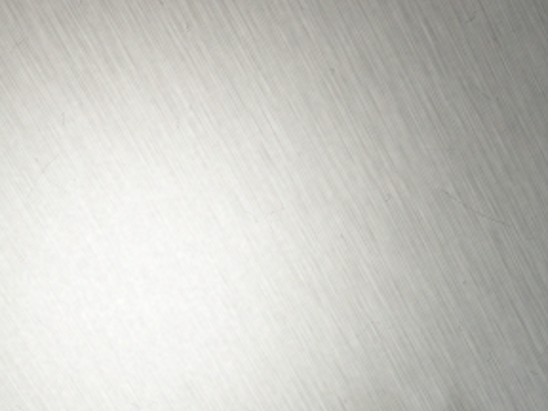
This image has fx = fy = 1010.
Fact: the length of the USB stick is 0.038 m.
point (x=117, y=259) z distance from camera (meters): 0.354
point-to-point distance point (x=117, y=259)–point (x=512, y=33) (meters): 0.153
